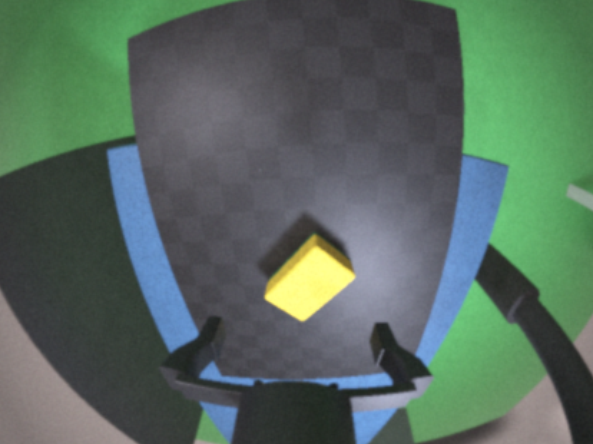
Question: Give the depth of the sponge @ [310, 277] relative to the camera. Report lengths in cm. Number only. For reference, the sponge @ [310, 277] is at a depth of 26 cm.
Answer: 26

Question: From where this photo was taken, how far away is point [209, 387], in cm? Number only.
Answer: 9.7

